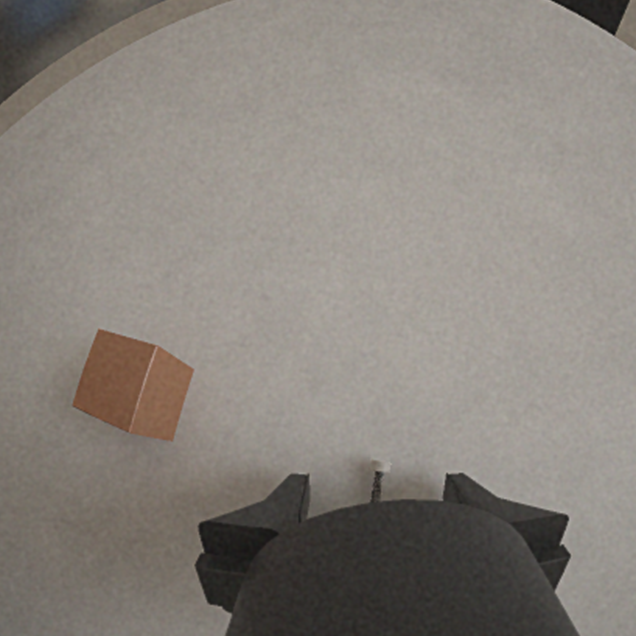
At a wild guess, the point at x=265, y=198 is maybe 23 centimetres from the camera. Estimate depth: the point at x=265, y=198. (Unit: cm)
18.5 centimetres
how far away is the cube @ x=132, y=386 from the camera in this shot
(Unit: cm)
11.6 centimetres
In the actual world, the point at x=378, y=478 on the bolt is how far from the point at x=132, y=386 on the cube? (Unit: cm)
9.5 centimetres
